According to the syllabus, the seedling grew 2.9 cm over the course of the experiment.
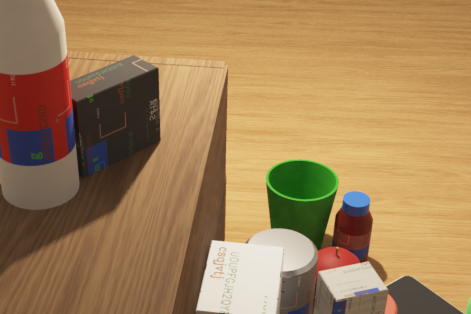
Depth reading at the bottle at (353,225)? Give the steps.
Actual size ≈ 4.1 cm
Edge pixels: (334, 223), (372, 229)
Apparent size = √((372 - 334)² + (229 - 223)²) = 38 px
Focal length ≈ 890 px
Depth = focal length × actual size / apparent size = 890 × 4.1 / 38 = 96.0 cm
